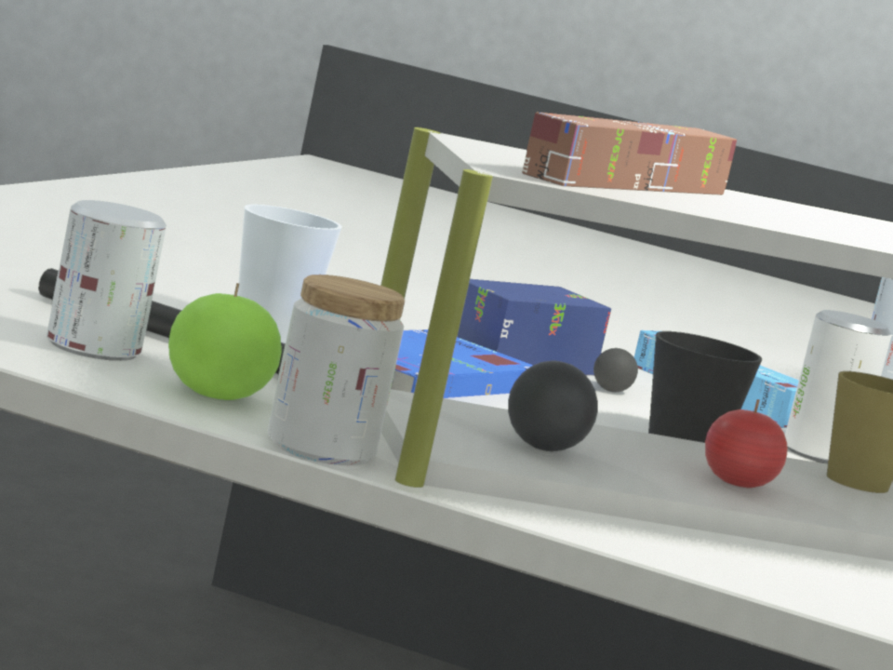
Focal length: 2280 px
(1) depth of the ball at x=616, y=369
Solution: 2.01 m
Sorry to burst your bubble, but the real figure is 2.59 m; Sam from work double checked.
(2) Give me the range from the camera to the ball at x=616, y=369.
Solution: 2.59 m
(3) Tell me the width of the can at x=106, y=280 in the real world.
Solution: 0.09 m
